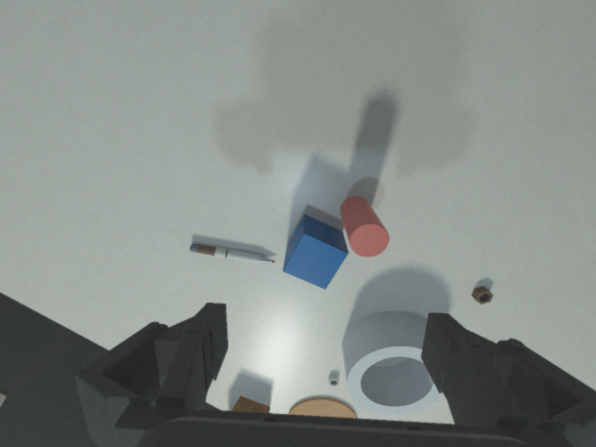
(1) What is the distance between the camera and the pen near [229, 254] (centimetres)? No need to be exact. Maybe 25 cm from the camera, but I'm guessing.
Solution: Its depth is about 28 cm.
